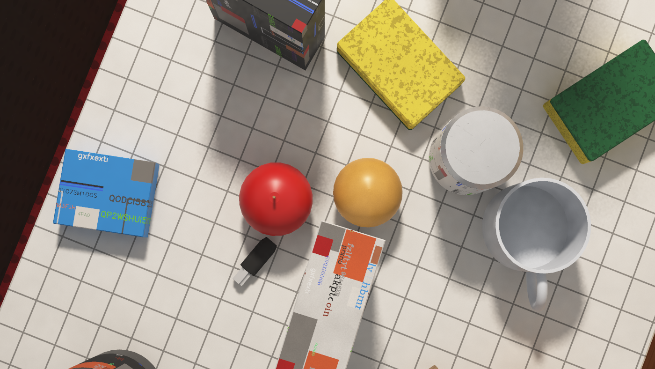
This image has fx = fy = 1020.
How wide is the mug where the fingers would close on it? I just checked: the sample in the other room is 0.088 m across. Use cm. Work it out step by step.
Distance from the camera ≈ 95.4 cm
Opposite edges: (502, 264), (584, 202)
Size in the image = √((584 − 502)² + (264 − 202)²) = 103 px
True size = distance from the camera × size in the image / focal length = 95.4 × 103 / 1020 = 9.6 cm
